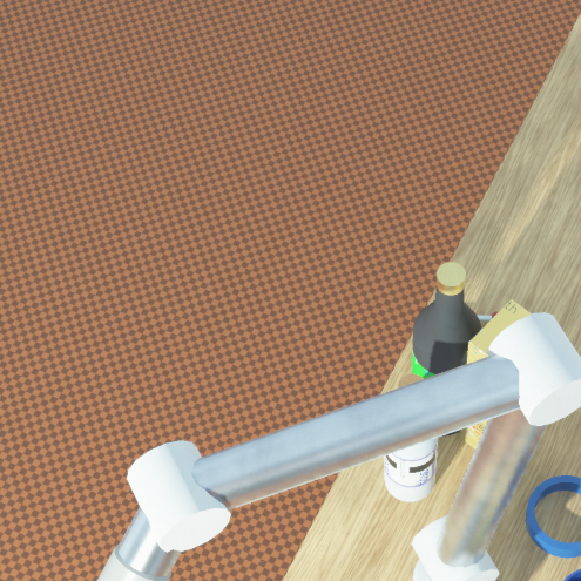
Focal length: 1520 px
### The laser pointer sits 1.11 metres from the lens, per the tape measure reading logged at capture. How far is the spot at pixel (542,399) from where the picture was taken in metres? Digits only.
1.28

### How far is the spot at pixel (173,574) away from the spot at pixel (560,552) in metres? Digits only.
1.14

